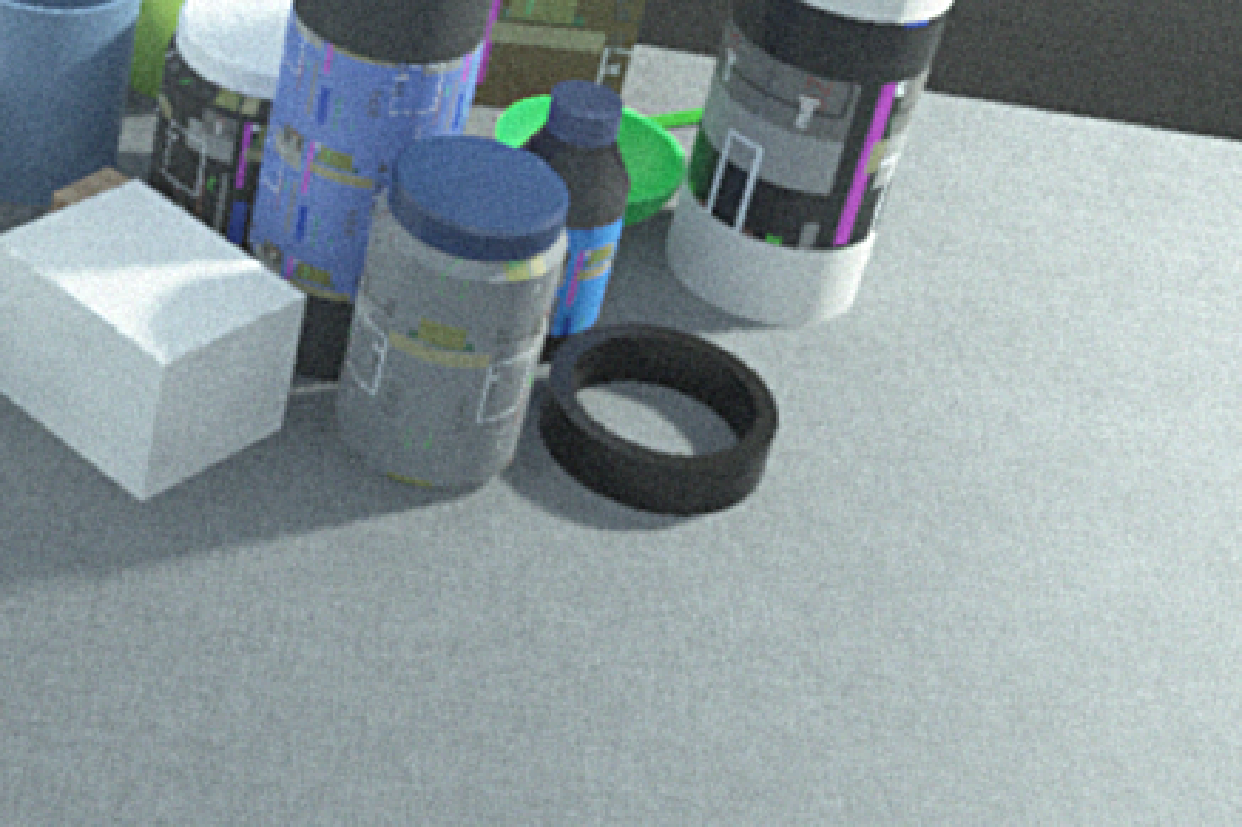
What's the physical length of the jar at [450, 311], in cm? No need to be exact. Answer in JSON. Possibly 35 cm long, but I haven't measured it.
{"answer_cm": 14}
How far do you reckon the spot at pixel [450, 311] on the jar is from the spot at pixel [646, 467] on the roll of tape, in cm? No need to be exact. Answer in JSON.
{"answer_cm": 11}
